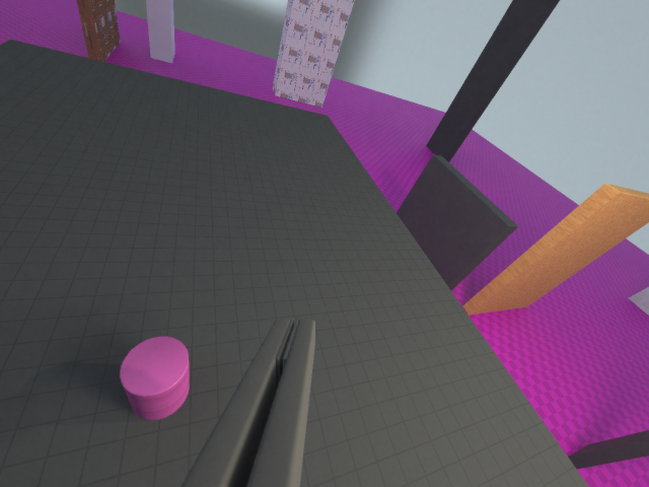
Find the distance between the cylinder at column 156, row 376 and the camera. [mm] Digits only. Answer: 135
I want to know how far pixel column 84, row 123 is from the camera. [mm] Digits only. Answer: 328
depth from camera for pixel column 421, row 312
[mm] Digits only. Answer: 282
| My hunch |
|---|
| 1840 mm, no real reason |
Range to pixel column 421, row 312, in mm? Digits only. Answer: 282
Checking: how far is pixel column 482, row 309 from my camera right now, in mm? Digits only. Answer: 1340
